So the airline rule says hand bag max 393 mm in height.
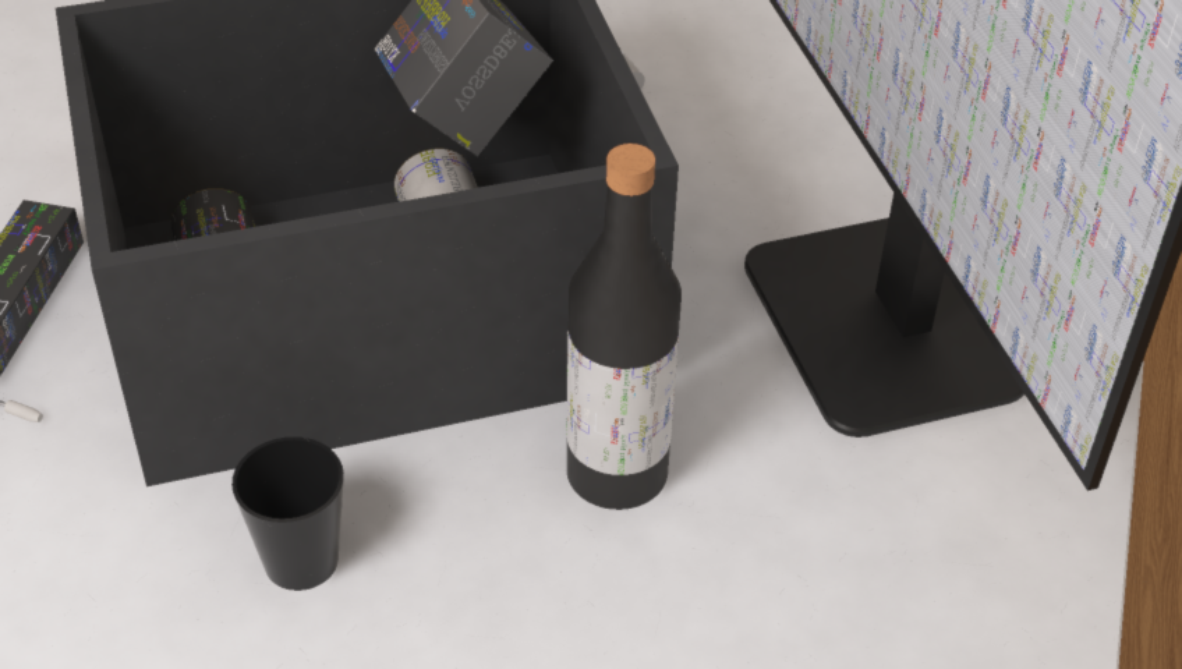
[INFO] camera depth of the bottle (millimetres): 1168
